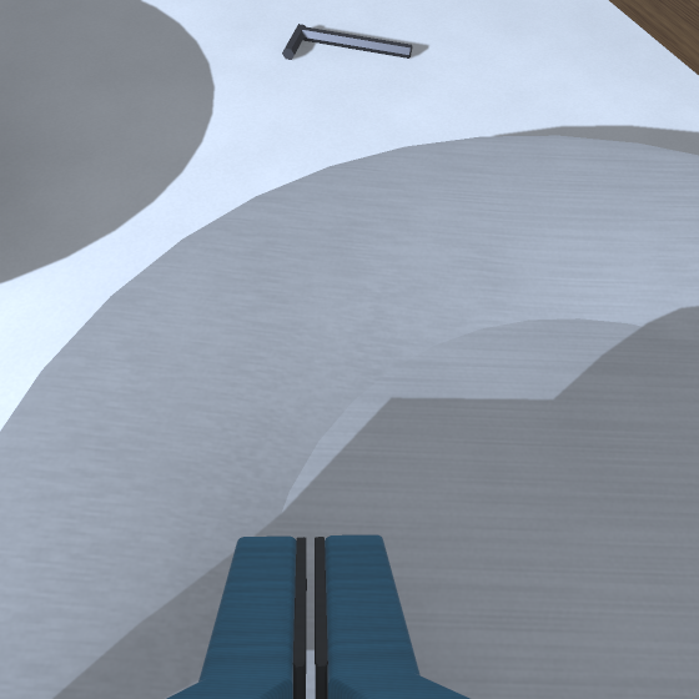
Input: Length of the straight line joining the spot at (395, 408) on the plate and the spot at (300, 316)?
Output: 2.5 centimetres
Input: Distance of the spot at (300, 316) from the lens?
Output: 12.3 centimetres
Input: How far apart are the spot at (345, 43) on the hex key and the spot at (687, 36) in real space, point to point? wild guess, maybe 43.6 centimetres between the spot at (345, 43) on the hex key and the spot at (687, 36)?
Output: 150.3 centimetres
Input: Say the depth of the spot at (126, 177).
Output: 15.8 centimetres
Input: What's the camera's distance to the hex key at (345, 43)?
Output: 19.2 centimetres
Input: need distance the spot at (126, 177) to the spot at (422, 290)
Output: 8 centimetres
